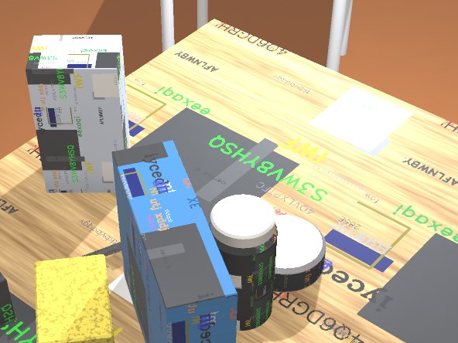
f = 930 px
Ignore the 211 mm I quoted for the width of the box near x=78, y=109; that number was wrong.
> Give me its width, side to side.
99 mm
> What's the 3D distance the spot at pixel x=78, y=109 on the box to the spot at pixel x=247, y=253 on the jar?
267 mm
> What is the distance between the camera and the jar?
819 mm
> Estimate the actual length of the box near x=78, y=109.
175 mm
